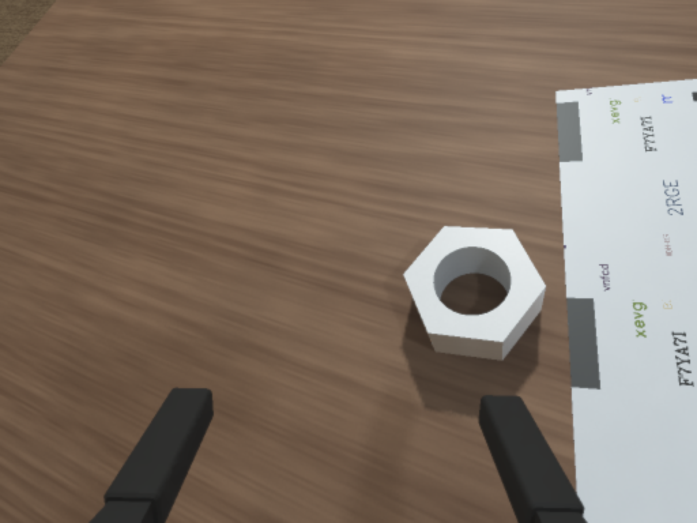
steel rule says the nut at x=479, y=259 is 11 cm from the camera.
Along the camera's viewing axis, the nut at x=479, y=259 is 11 cm out.
